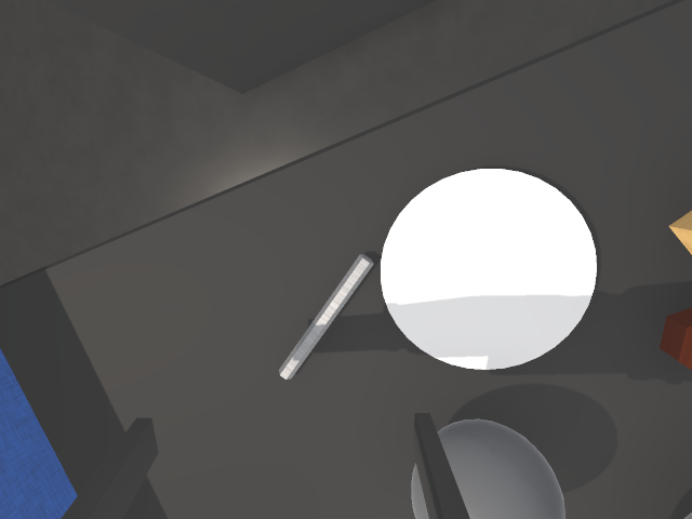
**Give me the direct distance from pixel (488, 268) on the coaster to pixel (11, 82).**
Straight-line distance, pixel (488, 268) on the coaster to pixel (11, 82): 117.8 centimeters.

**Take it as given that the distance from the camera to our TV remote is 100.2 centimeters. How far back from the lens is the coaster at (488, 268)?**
The distance from the camera to the coaster at (488, 268) is 17.5 centimeters.

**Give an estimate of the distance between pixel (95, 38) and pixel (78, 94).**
Straight-line distance, pixel (95, 38) to pixel (78, 94): 12.7 centimeters.

